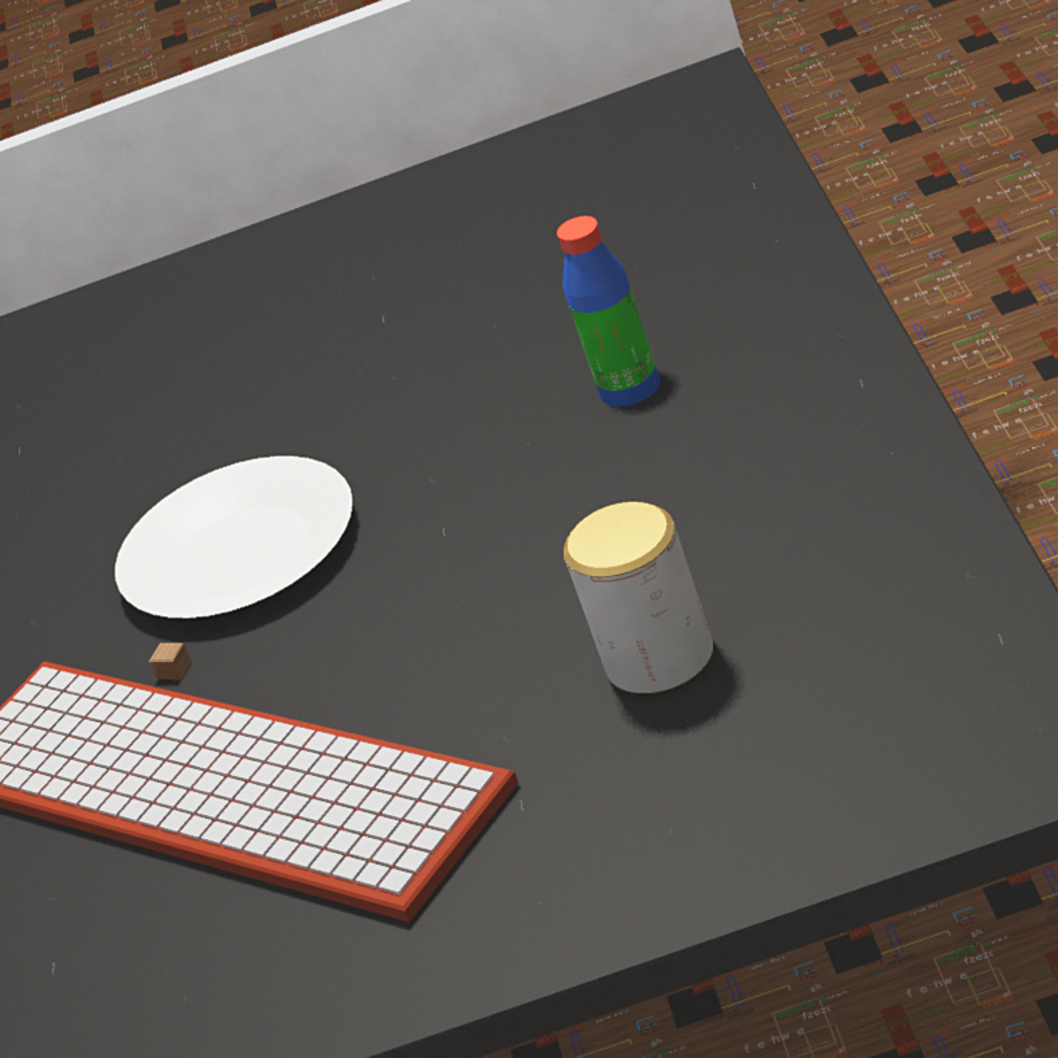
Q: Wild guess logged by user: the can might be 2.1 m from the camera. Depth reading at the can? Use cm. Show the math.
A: True size ≈ 12.6 cm
Edge pixels: (607, 507), (672, 687)
Size in the image = √((672 - 607)² + (687 - 507)²) = 191 px
Focal length ≈ 2920 px
Depth = focal length · true size / size in the image = 2920 · 12.6 / 191 = 192.6 cm
